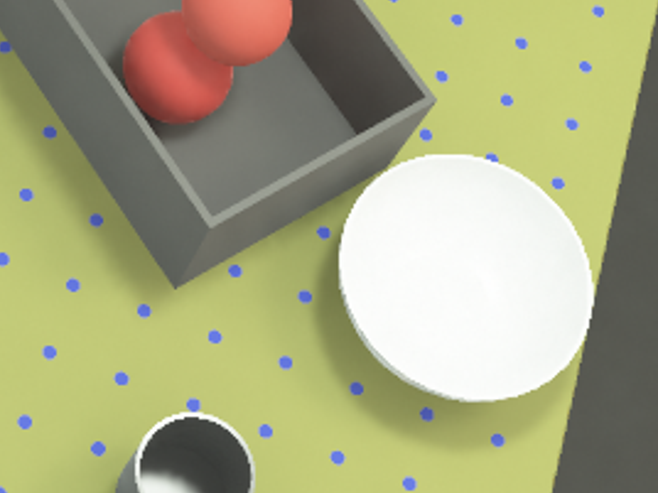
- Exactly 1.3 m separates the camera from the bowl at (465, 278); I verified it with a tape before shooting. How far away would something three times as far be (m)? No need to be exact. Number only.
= 3.9
